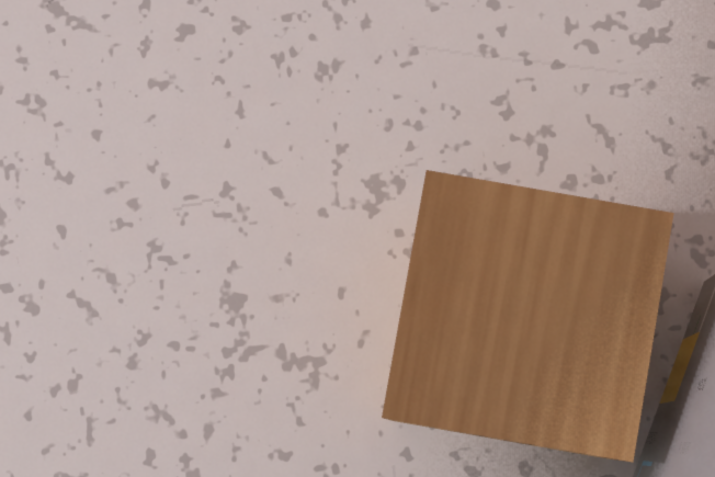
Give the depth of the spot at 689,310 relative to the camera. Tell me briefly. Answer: That's 32 centimeters.
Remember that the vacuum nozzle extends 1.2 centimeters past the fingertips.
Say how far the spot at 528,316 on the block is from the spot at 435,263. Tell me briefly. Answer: Estimated: 2 centimeters.
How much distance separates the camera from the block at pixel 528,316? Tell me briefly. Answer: It's roughly 27 centimeters from the lens.
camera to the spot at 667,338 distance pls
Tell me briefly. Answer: About 32 centimeters.
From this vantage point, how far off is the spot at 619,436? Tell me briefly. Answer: 27 centimeters or so.
